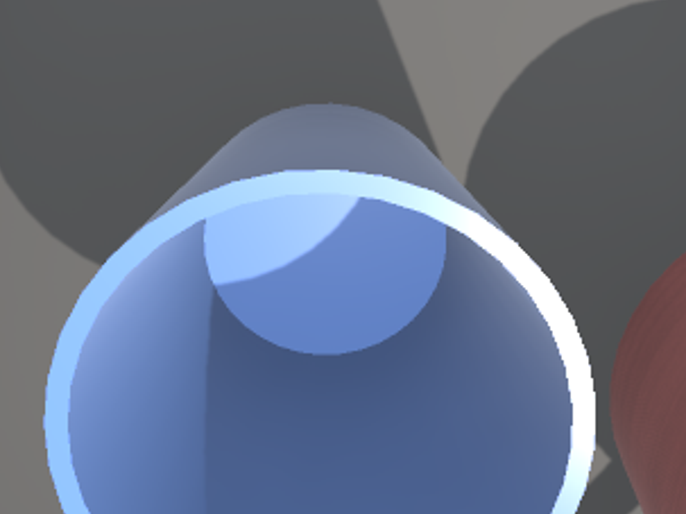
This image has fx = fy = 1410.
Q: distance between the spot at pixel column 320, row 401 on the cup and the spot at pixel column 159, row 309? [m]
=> 0.038
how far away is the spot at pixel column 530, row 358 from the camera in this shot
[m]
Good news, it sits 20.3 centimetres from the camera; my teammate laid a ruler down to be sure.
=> 0.203
